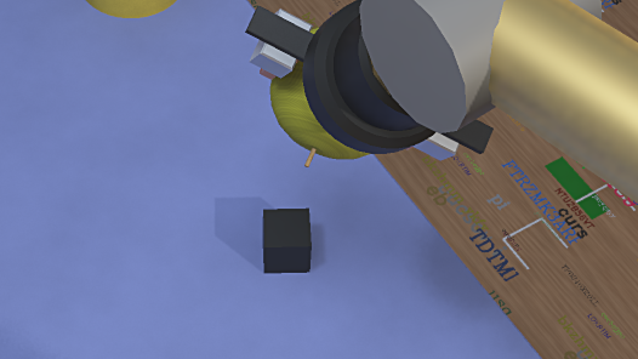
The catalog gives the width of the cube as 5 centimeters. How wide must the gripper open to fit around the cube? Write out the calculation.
True span ≈ 5.0 cm (your figure)
No estimate is needed, so the answer is 5.0 cm.
